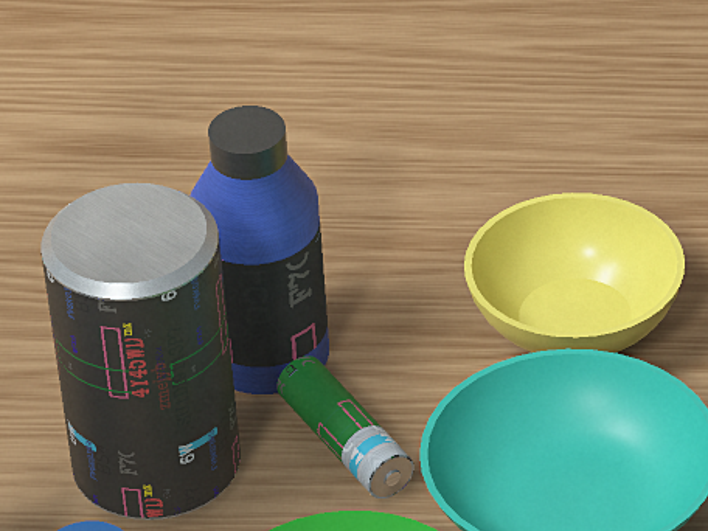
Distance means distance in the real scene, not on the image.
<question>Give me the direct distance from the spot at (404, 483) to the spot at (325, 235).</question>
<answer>0.5ft</answer>
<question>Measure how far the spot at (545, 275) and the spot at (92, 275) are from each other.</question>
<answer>0.8ft</answer>
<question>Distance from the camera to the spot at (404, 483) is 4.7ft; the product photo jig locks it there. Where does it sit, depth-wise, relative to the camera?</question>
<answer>4.7ft</answer>
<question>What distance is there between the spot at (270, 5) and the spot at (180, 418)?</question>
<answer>1.1ft</answer>
